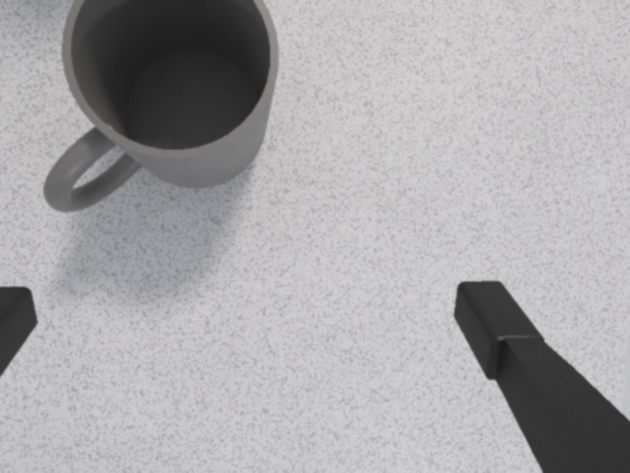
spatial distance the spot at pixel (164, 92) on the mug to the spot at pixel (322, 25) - 9 centimeters
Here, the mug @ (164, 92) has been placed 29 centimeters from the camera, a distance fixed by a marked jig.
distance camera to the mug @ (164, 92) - 29 centimeters
